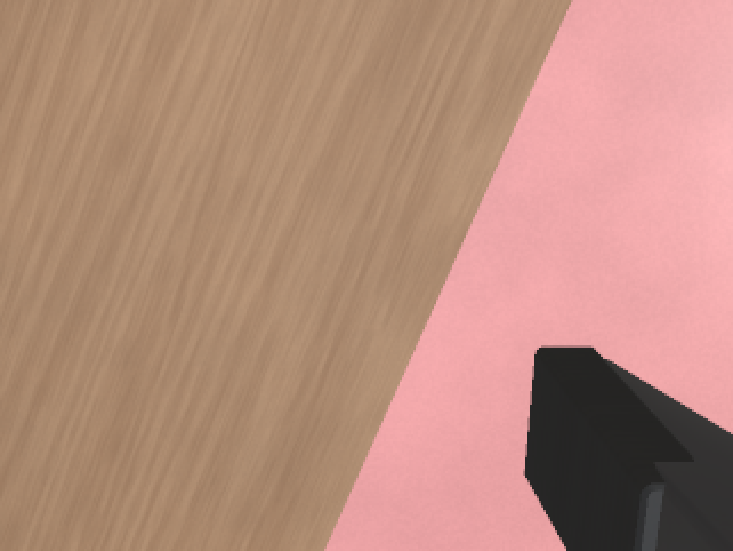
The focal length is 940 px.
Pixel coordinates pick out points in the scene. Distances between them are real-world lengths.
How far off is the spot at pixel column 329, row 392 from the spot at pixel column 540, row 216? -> 2.1 inches
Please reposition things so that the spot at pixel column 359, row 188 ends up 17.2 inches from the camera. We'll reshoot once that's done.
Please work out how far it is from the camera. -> 7.1 inches
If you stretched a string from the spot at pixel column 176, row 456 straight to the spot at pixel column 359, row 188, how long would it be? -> 2.6 inches
